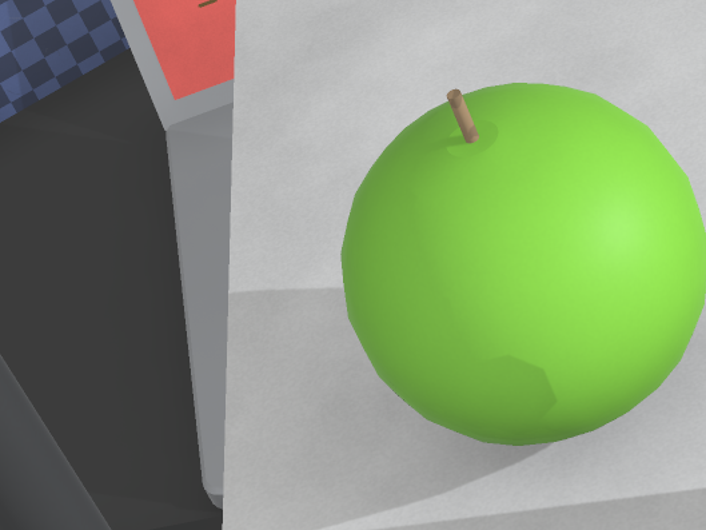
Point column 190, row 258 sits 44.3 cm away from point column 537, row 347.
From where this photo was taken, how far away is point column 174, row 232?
77.8 cm
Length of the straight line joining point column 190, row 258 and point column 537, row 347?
44.3 cm
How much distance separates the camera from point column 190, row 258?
75 cm
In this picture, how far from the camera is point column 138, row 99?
84 cm
